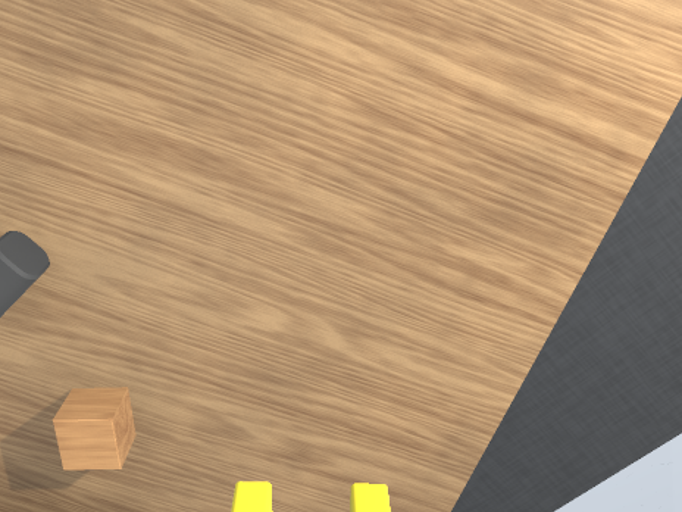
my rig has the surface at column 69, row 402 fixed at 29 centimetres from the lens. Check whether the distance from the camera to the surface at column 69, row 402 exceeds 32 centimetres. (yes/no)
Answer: No
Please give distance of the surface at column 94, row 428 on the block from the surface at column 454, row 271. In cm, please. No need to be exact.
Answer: 15
